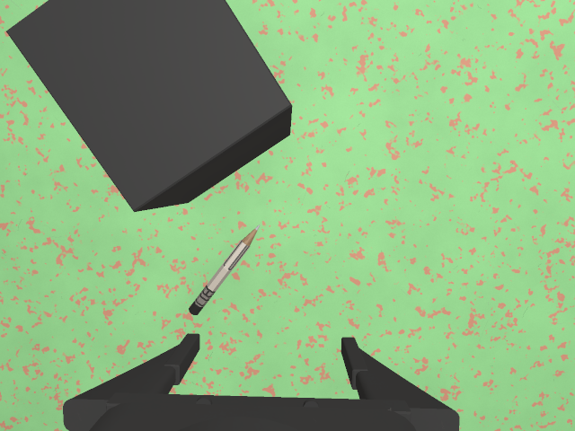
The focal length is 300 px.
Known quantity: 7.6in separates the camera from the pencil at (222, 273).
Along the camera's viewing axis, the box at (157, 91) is 4.7in out.
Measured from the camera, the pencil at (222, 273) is 7.6in away.
